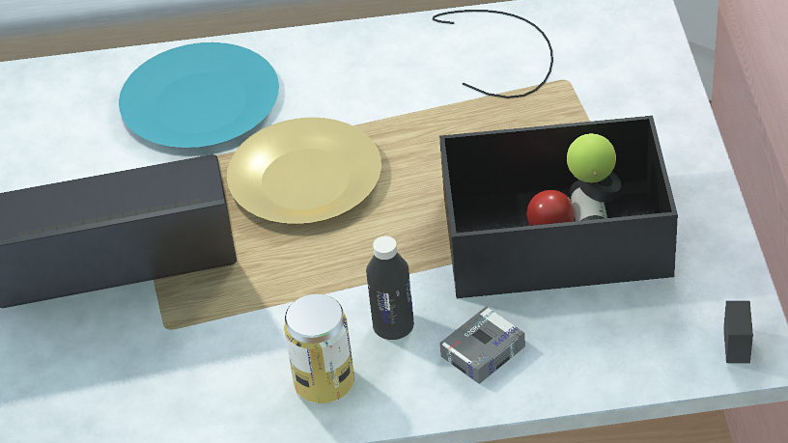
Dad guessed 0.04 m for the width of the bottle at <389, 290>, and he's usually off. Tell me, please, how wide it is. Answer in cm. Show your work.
Depth ≈ 233.2 cm
Endpoints: (368, 290), (410, 285)
Apparent size = sqrt((410 - 368)^2 + (290 - 285)^2) = 42 px
Focal length ≈ 1790 px
Physical size = depth * apparent size / focal length = 233.2 * 42 / 1790 = 5.5 cm
